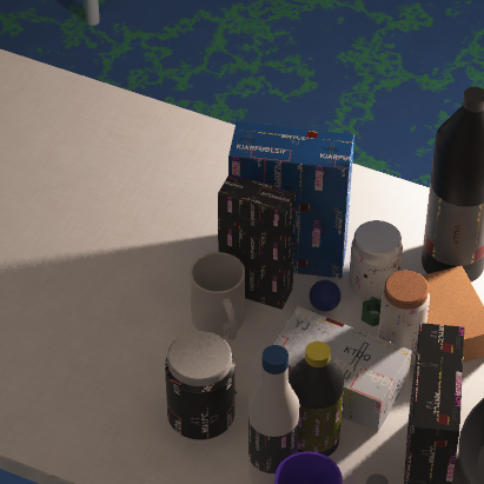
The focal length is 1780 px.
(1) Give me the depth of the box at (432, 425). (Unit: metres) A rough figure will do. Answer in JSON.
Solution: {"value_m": 2}
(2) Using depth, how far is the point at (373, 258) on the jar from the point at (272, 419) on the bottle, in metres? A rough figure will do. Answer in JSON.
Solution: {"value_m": 0.3}
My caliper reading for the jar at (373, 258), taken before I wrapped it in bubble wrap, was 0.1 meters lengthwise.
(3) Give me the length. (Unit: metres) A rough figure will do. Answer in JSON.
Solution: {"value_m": 0.1}
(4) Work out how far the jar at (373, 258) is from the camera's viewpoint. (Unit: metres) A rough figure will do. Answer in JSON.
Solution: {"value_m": 2.2}
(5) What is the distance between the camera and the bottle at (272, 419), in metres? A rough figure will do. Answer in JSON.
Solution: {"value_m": 1.9}
